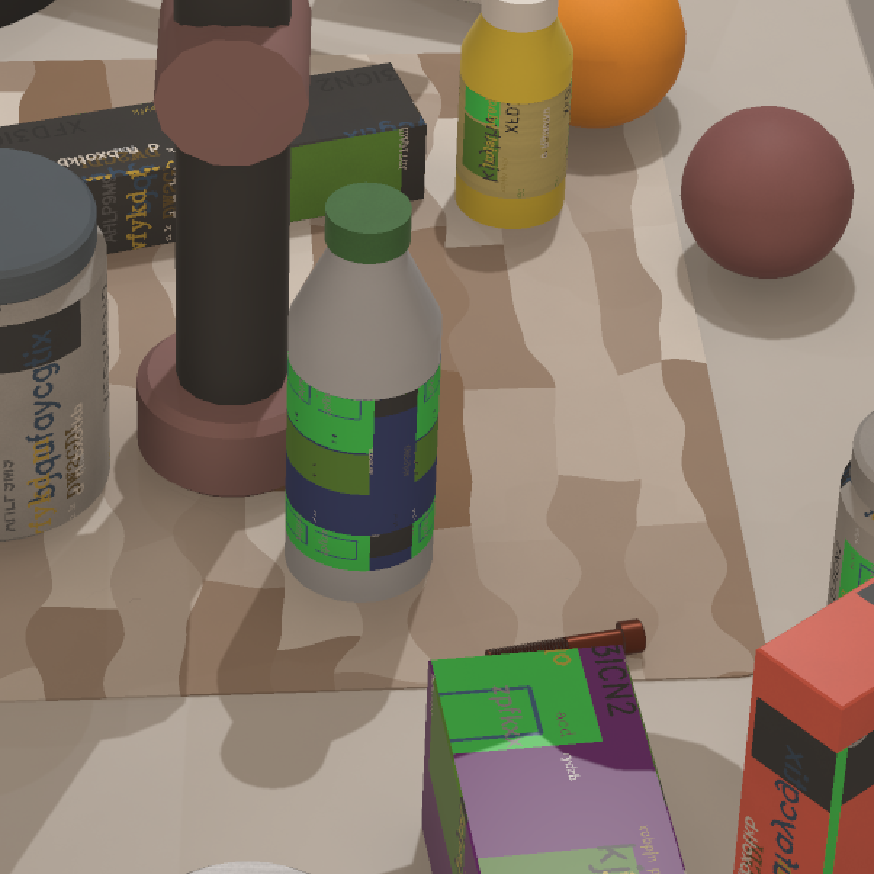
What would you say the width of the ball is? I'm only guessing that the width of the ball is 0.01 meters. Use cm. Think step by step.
Distance from the camera ≈ 180.3 cm
Endpoints: (681, 192), (852, 192)
Apparent size = 852 − 681 = 171 px
Focal length ≈ 4610 px
True size = distance from the camera × apparent size / focal length = 180.3 × 171 / 4610 = 6.7 cm
